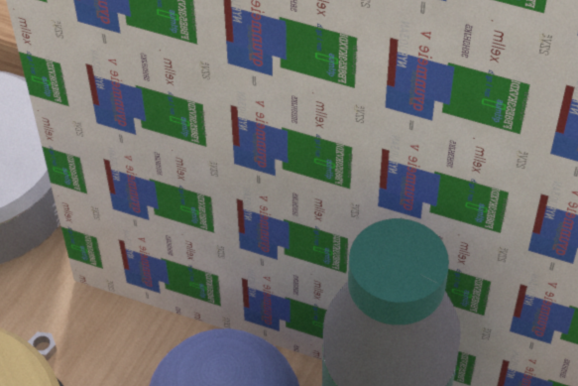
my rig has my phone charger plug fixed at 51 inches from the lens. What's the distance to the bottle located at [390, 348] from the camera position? 16.7 inches.
